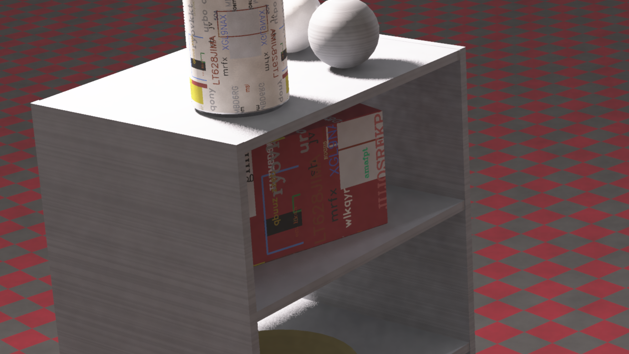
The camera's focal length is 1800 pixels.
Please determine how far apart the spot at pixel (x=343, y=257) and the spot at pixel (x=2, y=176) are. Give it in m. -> 1.57 m.
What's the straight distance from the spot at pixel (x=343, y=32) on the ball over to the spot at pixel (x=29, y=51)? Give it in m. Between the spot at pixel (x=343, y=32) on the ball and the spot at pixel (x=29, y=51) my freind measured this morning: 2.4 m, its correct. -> 2.4 m.
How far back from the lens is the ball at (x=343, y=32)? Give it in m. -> 1.47 m.
